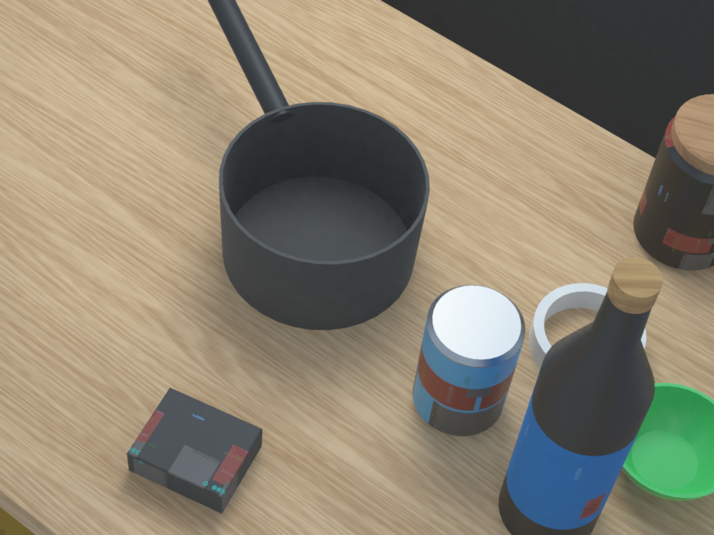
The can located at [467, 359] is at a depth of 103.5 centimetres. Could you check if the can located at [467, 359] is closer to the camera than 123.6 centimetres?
Yes.
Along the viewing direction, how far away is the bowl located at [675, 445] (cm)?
112.7 centimetres.
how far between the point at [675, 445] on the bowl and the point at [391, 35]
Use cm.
49.8 centimetres.
